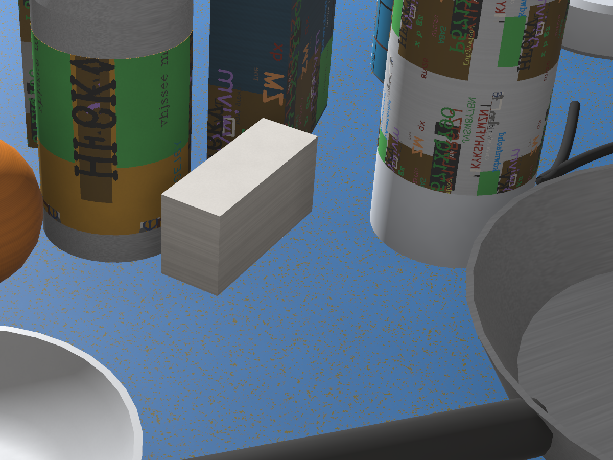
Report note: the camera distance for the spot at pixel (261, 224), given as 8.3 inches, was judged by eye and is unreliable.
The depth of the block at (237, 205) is 21.9 inches.
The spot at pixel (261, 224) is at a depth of 23 inches.
